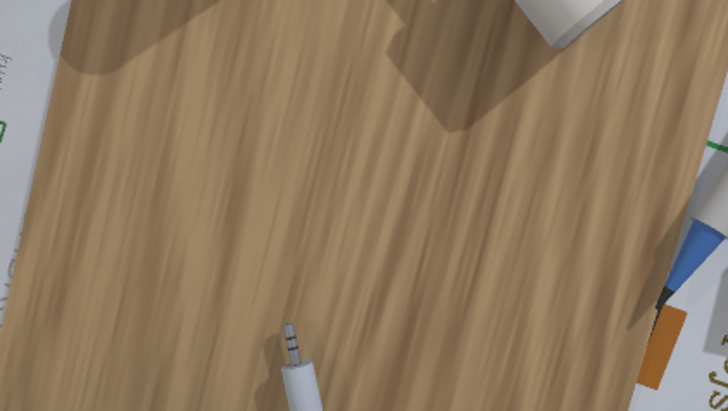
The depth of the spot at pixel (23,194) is 26.1cm.
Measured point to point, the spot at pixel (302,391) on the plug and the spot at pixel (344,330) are 2.4cm apart.
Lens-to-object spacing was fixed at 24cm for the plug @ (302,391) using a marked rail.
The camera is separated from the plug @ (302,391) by 24cm.
